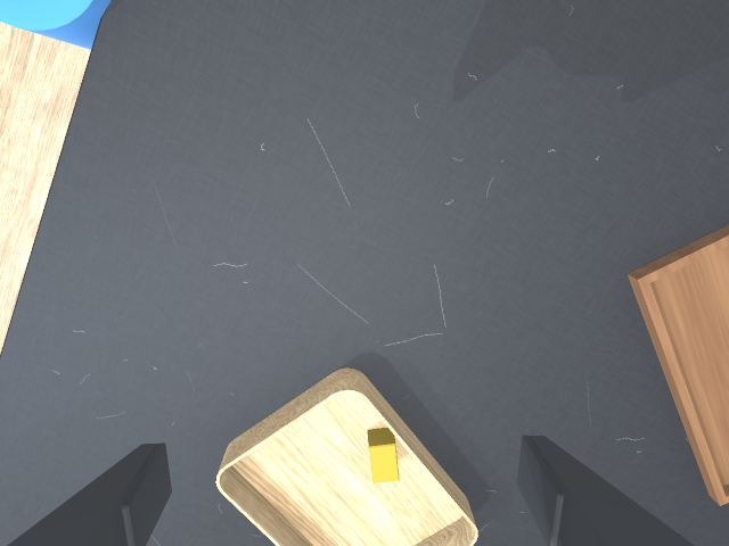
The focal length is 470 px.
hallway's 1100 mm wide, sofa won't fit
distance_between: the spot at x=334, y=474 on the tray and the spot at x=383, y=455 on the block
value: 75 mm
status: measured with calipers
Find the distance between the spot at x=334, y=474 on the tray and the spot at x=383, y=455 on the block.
75 mm

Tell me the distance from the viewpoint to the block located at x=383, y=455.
about 463 mm

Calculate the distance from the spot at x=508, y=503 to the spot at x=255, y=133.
about 478 mm

